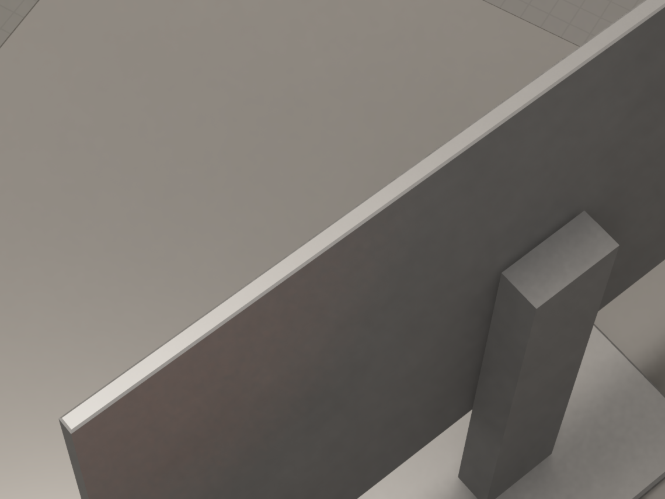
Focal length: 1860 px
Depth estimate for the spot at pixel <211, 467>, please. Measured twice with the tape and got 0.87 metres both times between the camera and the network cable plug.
0.824 metres.
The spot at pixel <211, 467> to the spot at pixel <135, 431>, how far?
0.097 metres.
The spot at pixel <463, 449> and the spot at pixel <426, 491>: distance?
0.036 metres.
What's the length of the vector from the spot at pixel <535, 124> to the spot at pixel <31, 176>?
0.539 metres.
